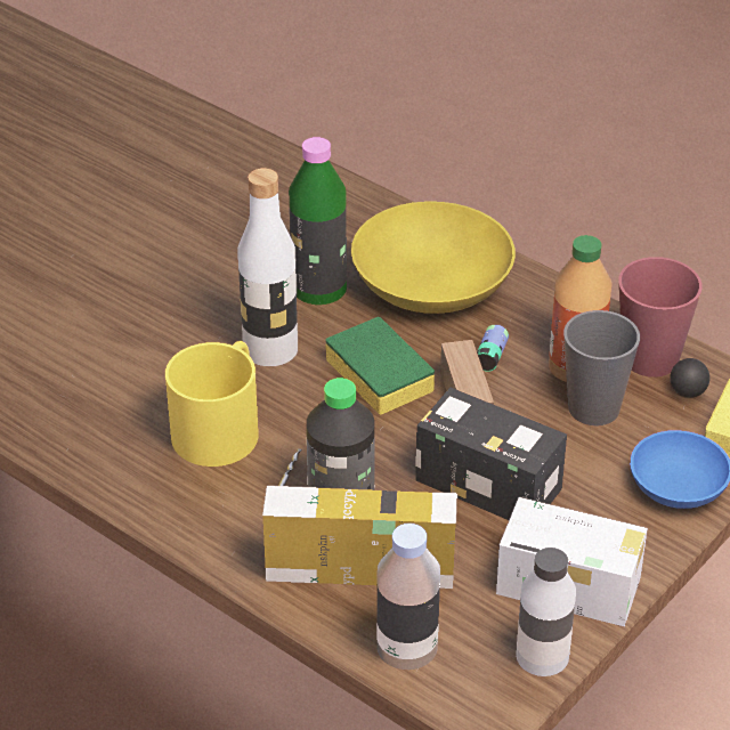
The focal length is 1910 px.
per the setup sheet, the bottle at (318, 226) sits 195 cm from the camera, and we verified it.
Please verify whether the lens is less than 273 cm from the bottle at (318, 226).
Yes.
